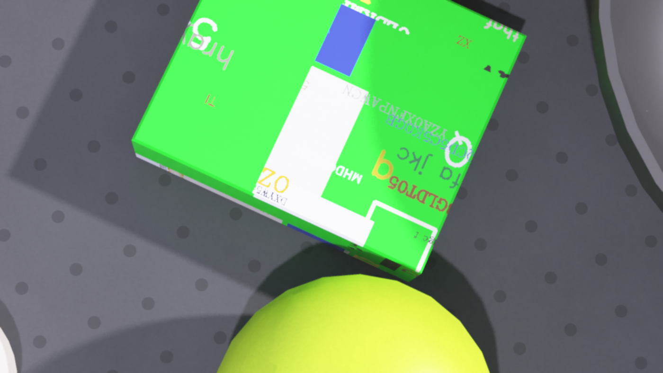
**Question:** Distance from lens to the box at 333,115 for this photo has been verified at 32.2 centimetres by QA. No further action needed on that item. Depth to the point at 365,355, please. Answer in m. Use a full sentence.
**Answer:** The point at 365,355 is at a depth of 0.283 meters.

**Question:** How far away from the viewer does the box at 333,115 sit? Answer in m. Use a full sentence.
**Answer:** The depth of the box at 333,115 is 0.322 meters.

